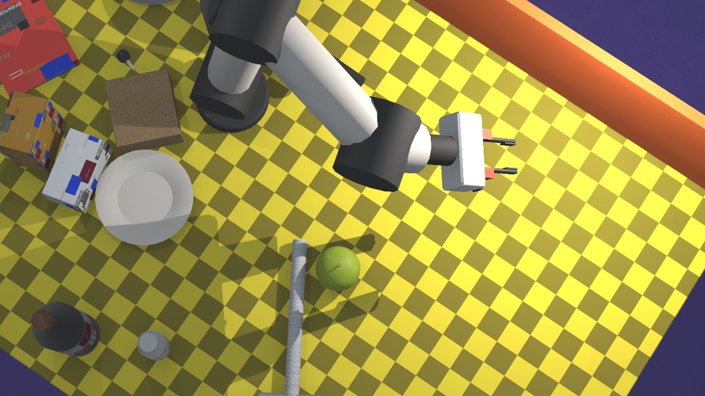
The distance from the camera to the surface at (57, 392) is 2.74 m.
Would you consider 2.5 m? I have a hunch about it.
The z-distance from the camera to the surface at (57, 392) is 2.74 m.
